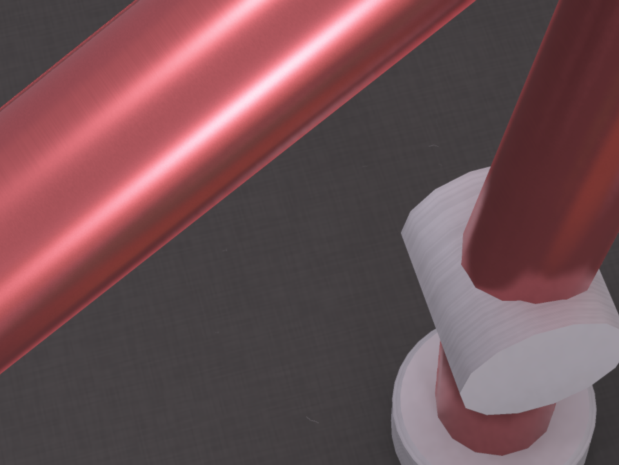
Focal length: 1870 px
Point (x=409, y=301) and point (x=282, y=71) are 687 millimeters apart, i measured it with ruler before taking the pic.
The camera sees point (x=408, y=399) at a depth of 1271 millimeters.
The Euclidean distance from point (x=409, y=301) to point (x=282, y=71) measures 687 millimeters.
